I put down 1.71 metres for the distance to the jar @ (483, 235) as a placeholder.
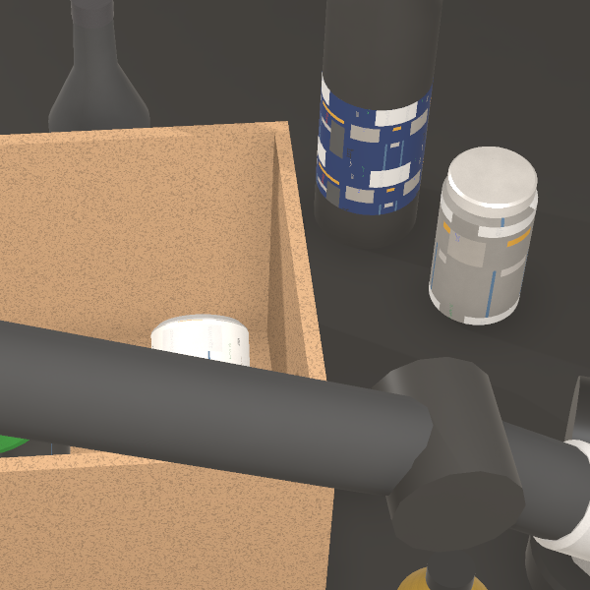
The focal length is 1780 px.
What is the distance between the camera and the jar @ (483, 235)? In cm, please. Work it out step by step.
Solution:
True span ≈ 14.7 cm
Endpoints: (472, 323), (496, 147)
Span in pixels = √((496 − 472)² + (323 − 147)²) = 178 px
Depth = focal length × true span ÷ span in pixels = 1780 × 14.7 ÷ 178 = 147.0 cm
